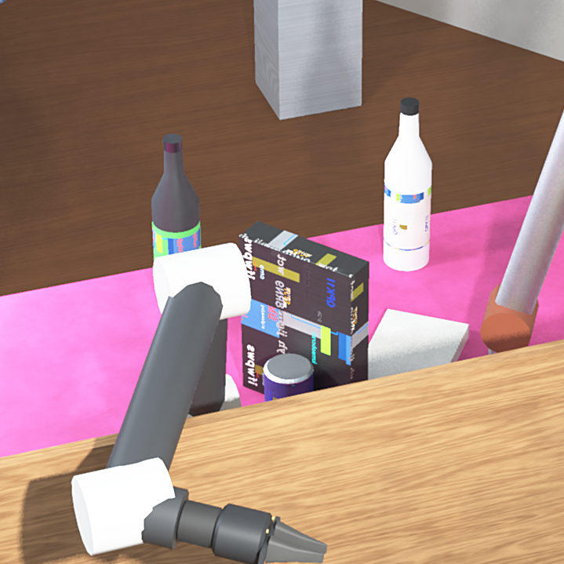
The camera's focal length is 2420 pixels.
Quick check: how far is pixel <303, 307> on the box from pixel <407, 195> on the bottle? About 1.4 feet apart.
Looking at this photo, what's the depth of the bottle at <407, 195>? About 12.9 feet from the camera.
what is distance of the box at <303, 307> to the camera That's 11.8 feet.
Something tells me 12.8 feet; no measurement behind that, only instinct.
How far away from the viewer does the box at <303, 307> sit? 11.8 feet, roughly.
